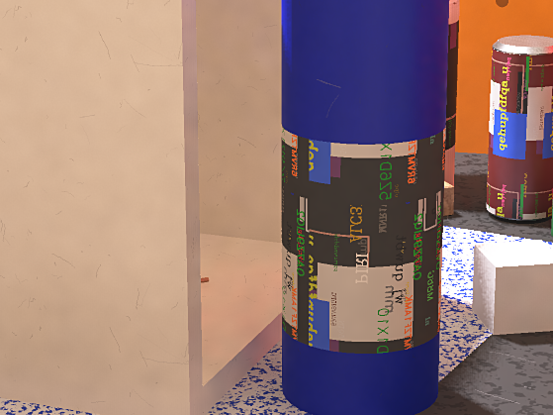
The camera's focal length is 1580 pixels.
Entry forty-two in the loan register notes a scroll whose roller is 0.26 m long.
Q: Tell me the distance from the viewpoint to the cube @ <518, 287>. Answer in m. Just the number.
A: 0.973
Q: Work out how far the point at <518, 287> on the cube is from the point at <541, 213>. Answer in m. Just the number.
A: 0.225
